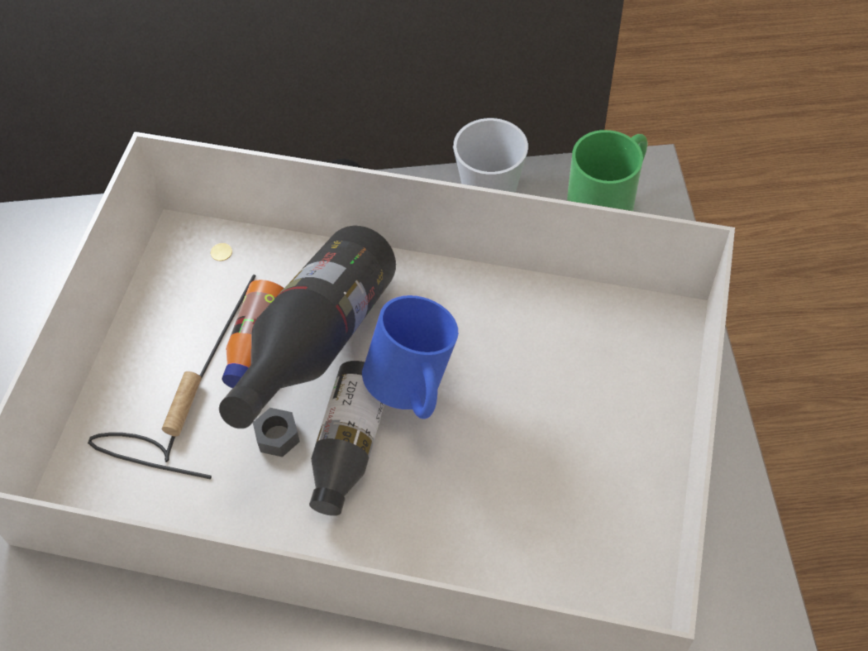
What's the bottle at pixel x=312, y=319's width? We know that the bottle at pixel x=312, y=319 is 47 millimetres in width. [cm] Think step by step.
Actual size = 4.7 cm, as given
No estimate is needed, so the answer is 4.7 cm.
